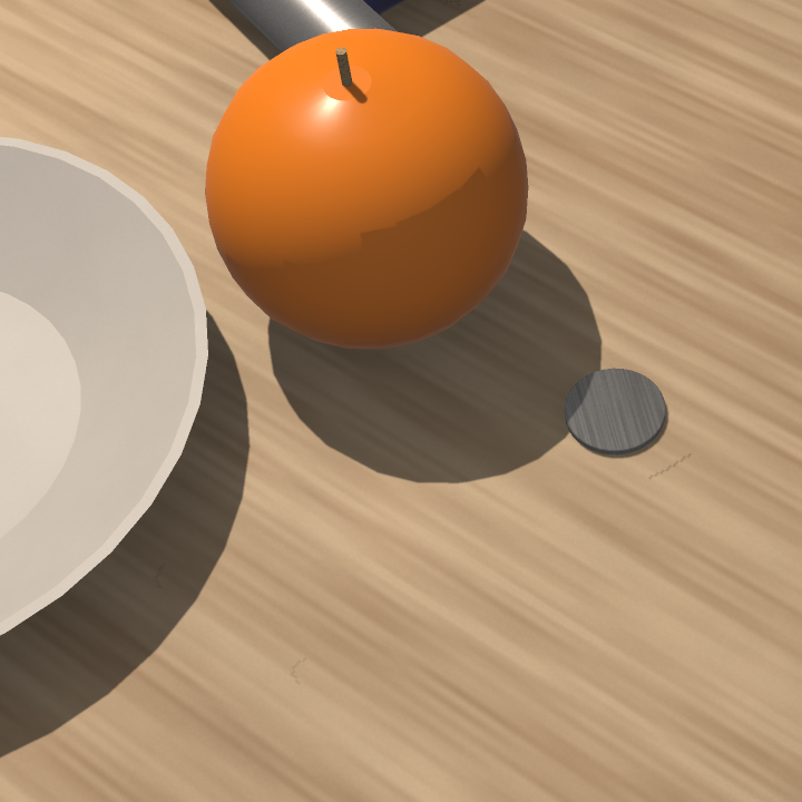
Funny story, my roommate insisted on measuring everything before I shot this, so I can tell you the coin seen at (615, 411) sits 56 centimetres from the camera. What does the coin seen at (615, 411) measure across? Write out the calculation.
Depth: about 56.0 cm (given)
Edge pixels: (565, 411), (665, 411)
Size in pixels = 665 - 565 = 100 px
Focal length: about 1770 px
Real size = depth * size in pixels / focal length = 56.0 * 100 / 1770 = 3.2 cm
